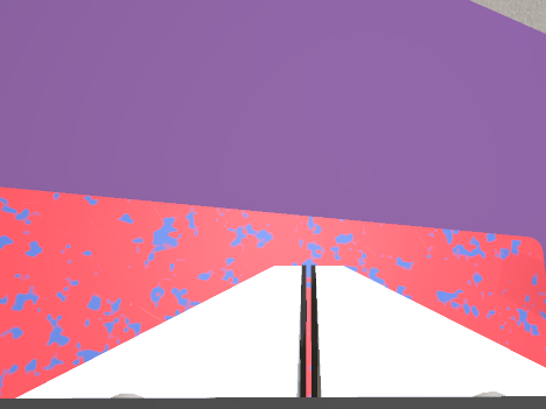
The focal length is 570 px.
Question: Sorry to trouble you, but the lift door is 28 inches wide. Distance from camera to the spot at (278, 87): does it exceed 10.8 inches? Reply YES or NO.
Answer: YES

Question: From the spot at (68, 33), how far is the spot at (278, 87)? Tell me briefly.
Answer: Straight line: 5.6 inches.

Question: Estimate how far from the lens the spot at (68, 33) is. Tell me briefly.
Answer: Maybe 15 inches.

